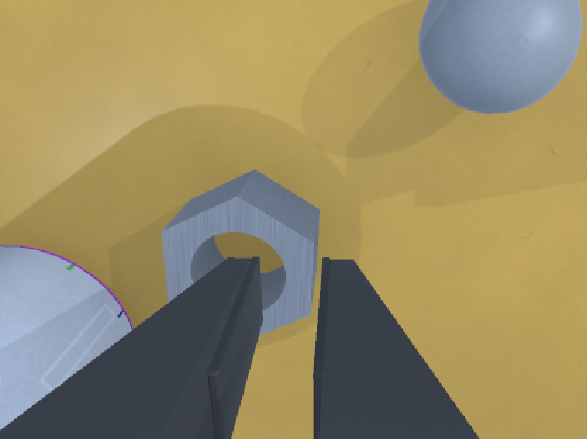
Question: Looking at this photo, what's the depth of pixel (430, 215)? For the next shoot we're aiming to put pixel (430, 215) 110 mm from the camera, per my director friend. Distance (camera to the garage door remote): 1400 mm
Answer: 126 mm

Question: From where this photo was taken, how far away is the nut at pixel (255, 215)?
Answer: 110 mm

